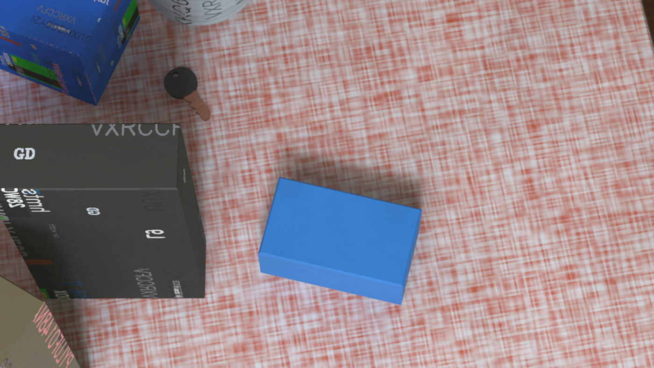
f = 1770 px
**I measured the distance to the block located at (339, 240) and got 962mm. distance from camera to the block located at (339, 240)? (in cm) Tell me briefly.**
In camera coordinates, the block located at (339, 240) has a depth of 96.2 cm.

